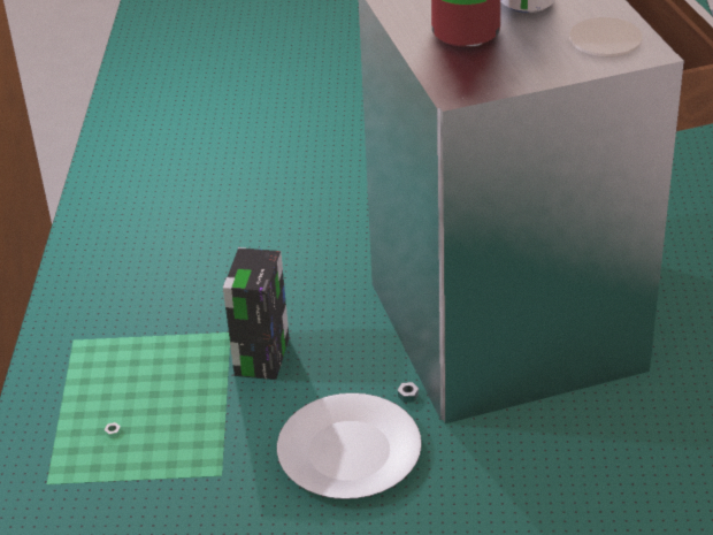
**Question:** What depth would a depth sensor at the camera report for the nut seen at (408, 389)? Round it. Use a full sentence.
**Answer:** The distance from the camera to the nut seen at (408, 389) is 211 centimeters.

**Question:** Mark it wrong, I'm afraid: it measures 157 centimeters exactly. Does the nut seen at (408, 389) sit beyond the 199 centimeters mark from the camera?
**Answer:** No

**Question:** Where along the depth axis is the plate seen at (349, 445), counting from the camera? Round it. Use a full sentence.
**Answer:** The camera is separated from the plate seen at (349, 445) by 151 centimeters.

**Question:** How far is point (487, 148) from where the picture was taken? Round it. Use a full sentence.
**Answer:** The distance from the camera to point (487, 148) is 133 centimeters.

